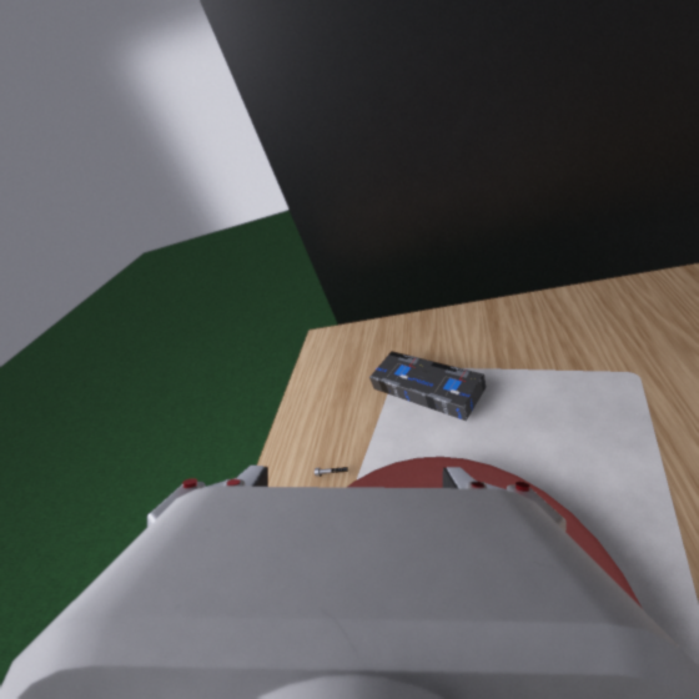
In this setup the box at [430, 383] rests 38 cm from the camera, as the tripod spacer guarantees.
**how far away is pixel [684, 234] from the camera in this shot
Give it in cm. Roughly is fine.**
53

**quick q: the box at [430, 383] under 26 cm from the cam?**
no

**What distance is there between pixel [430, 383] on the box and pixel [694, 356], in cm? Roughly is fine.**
24

